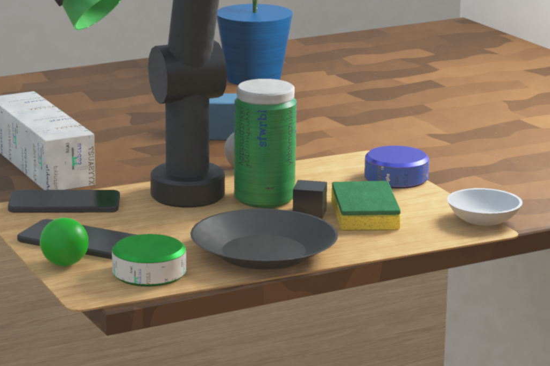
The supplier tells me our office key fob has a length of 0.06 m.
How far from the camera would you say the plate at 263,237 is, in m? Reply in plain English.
It's 2.11 m away.

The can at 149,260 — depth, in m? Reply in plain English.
1.96 m or so.

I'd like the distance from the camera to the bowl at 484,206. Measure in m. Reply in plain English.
About 2.2 m.

